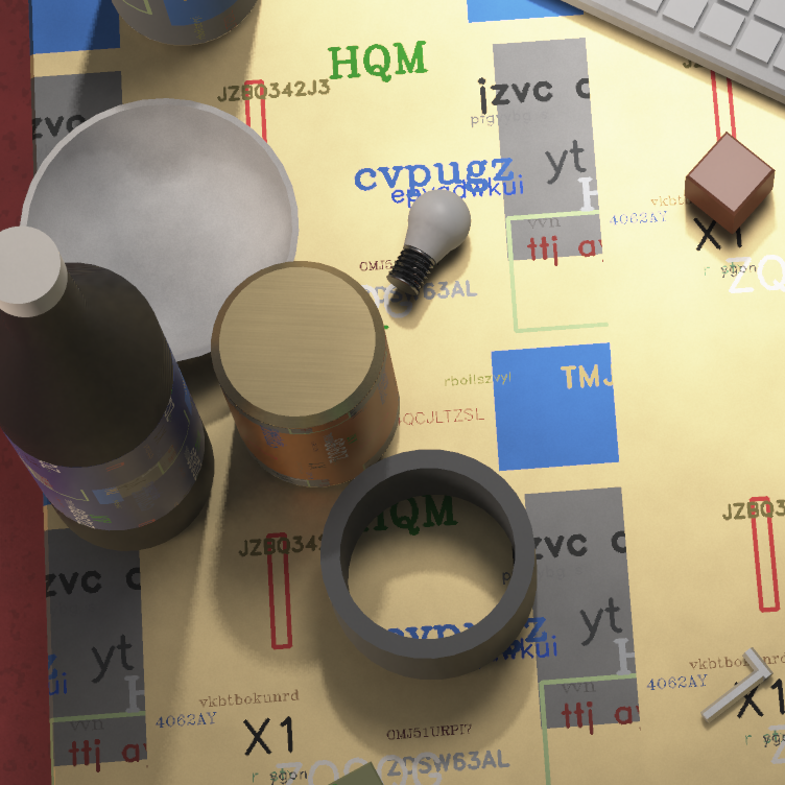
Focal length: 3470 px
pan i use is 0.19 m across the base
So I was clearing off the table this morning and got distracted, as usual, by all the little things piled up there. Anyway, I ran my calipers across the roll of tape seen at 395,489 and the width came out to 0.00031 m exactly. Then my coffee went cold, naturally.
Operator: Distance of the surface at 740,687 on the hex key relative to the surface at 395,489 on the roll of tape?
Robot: about 0.18 m
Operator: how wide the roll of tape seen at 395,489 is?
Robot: Roughly 0.09 m. The 0.00031 m figure must have the wrong number or unit.
